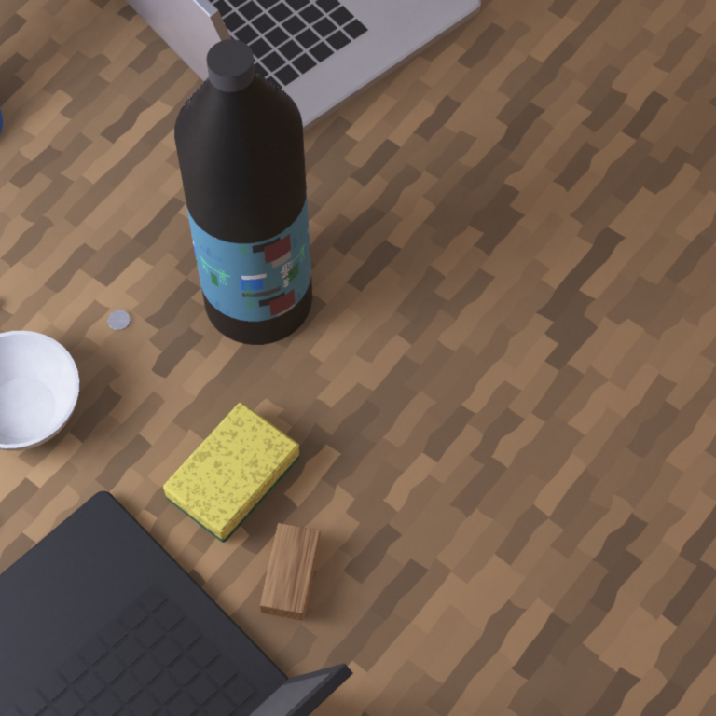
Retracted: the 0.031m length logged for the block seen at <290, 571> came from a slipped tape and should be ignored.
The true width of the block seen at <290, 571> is 0.033m.
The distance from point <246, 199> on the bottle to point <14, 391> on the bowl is 0.29m.
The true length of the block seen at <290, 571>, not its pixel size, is 0.068m.
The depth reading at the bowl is 1.287m.
